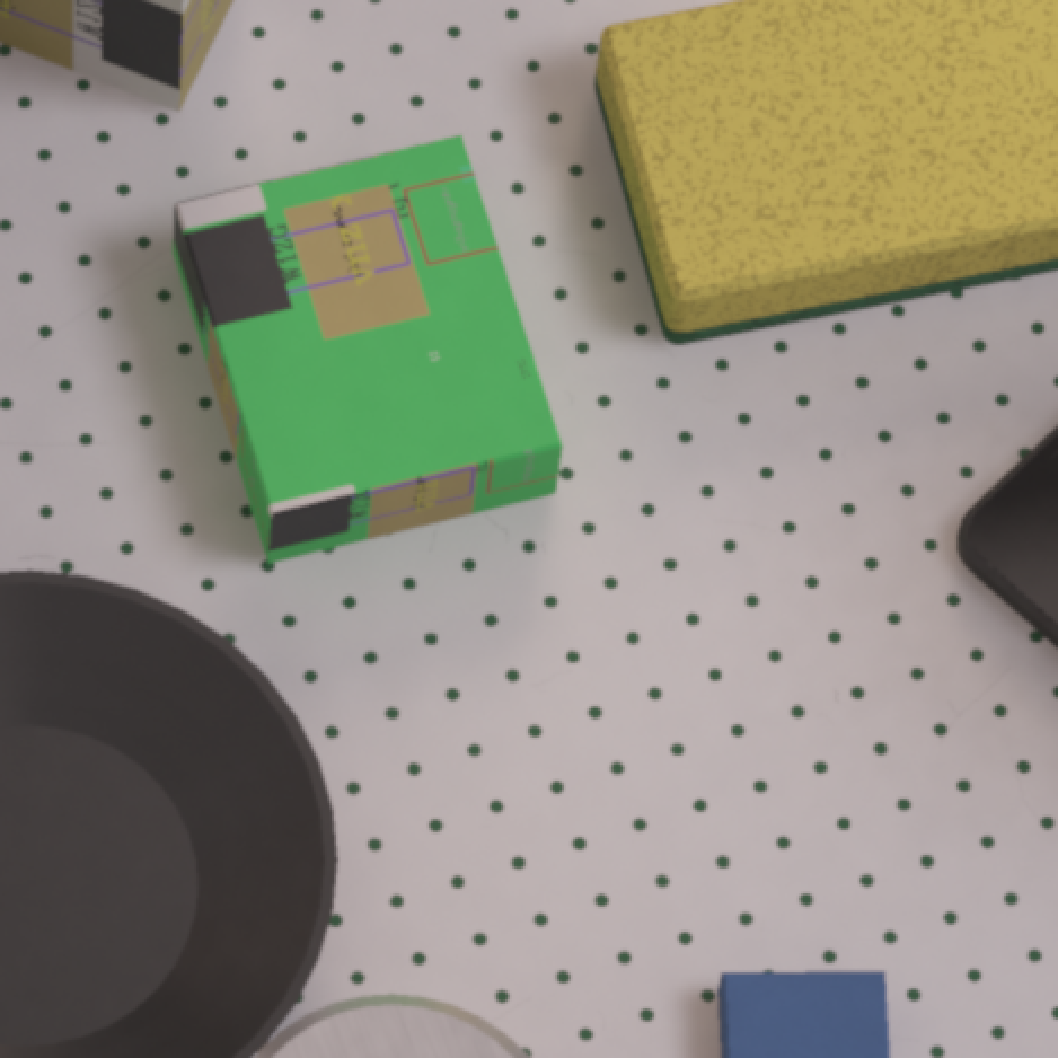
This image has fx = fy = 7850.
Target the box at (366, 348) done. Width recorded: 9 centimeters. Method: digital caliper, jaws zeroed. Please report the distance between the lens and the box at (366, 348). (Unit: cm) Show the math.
Real span ≈ 9.0 cm (from the question)
Edges: (218, 393), (515, 302)
Span in the image = √((515 − 218)² + (393 − 302)²) = 311 px
Depth = focal length × real span ÷ span in the image = 7850 × 9.0 ÷ 311 = 227.2 cm
